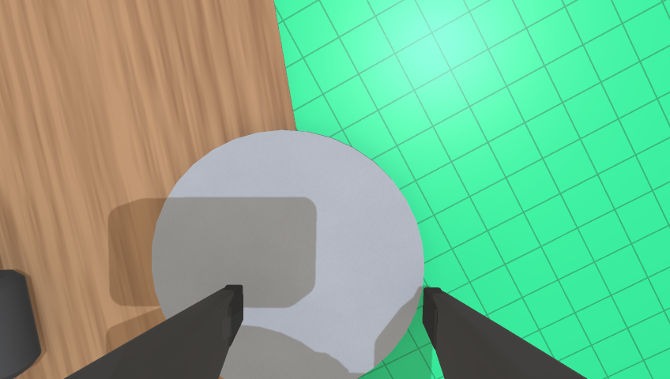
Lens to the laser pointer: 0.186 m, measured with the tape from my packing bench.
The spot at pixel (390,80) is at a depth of 0.161 m.
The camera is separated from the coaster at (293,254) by 0.166 m.
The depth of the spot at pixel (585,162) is 0.162 m.
